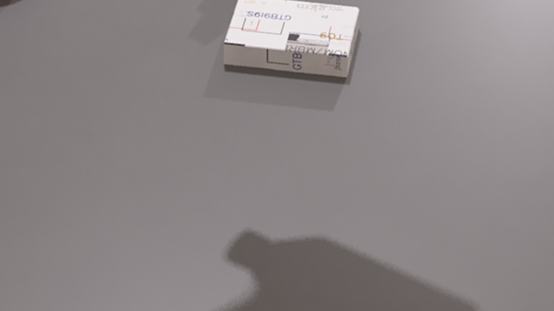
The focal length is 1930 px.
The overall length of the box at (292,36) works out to 0.1 m.
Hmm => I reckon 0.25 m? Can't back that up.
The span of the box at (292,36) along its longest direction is 0.1 m.
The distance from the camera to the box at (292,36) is 1.58 m.
